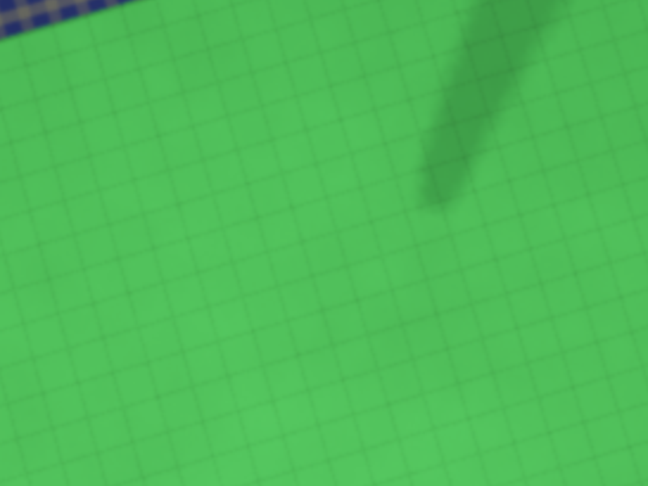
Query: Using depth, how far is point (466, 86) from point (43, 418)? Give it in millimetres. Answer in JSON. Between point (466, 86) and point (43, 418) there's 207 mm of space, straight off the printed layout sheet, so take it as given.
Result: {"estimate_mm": 207}
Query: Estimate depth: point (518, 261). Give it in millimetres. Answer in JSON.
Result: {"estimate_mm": 412}
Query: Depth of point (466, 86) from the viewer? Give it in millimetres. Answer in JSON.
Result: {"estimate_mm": 425}
